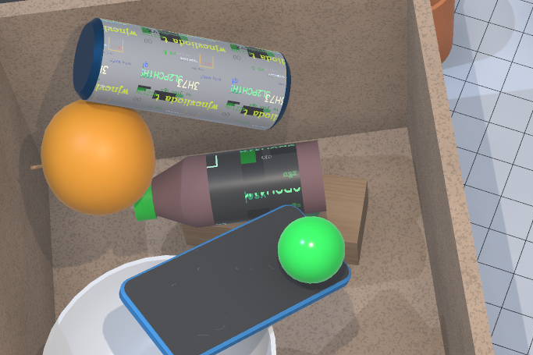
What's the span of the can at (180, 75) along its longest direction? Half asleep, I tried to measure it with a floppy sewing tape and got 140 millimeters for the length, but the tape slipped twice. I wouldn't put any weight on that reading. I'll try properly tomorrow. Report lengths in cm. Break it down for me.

Distance from the camera: about 107.1 cm
Edges: (75, 56), (288, 96)
Apparent span = sqrt((288 - 75)^2 + (96 - 56)^2) = 217 px
Focal length: about 1660 px
True span = distance from the camera * apparent span / focal length = 107.1 * 217 / 1660 = 14.0 cm
